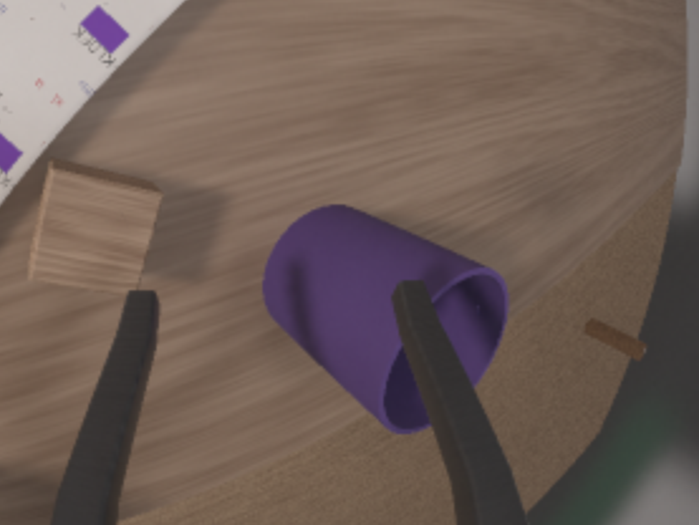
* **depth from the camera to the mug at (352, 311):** 7.8 inches
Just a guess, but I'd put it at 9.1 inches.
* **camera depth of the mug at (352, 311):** 7.8 inches
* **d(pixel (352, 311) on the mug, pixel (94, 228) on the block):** 4.5 inches
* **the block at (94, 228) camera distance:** 6.3 inches
